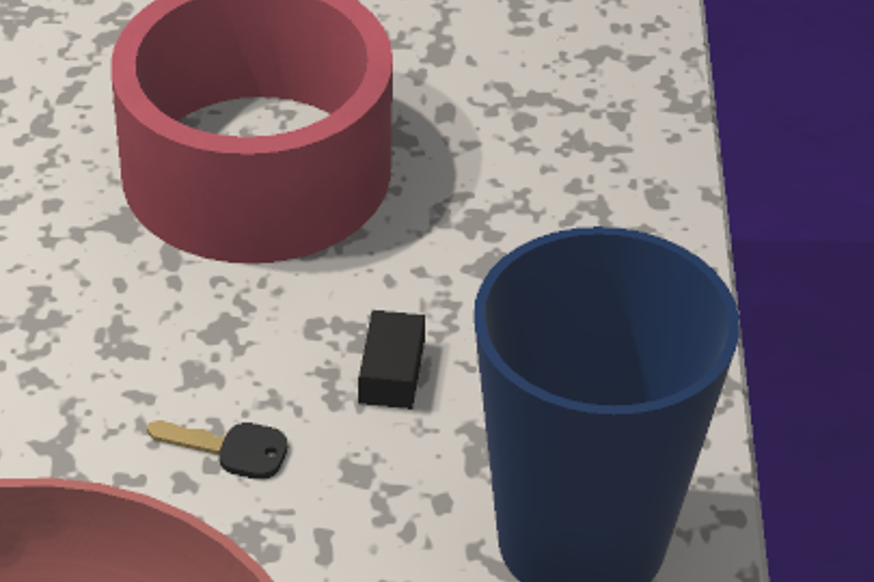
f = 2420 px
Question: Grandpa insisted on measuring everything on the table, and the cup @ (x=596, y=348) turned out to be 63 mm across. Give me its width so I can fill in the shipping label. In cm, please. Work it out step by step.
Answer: Real size: about 6.3 cm (from the question)
No estimate is needed, so the answer is 6.3 cm.
